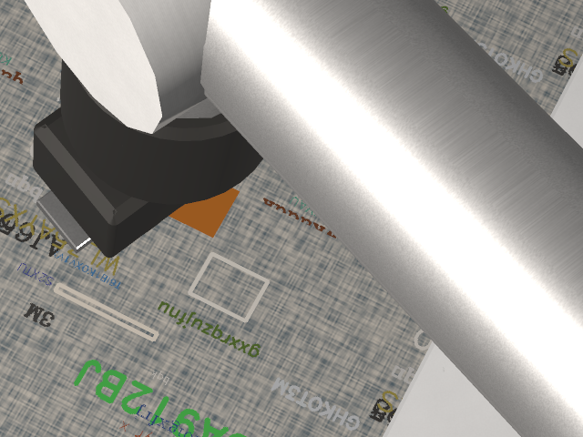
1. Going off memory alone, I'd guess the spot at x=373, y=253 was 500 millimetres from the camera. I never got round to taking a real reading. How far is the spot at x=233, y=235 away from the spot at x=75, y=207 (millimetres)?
1060
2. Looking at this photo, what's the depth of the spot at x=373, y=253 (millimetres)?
598
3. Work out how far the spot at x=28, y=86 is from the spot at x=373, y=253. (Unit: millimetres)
1322
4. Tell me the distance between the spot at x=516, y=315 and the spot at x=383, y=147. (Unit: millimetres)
55
